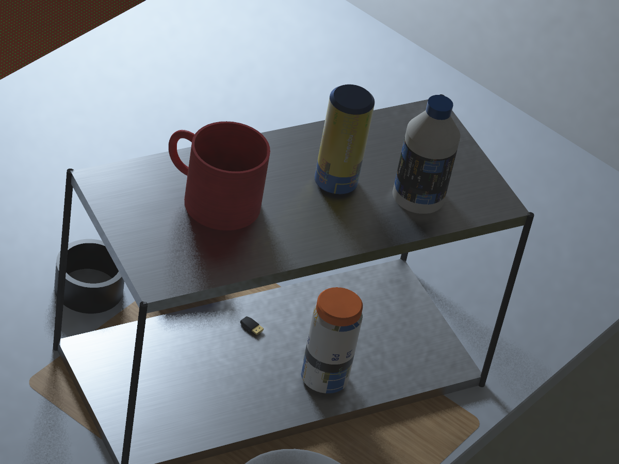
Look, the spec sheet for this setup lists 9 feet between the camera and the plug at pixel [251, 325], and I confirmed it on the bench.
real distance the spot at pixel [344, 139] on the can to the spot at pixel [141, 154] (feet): 2
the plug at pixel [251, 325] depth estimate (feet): 9
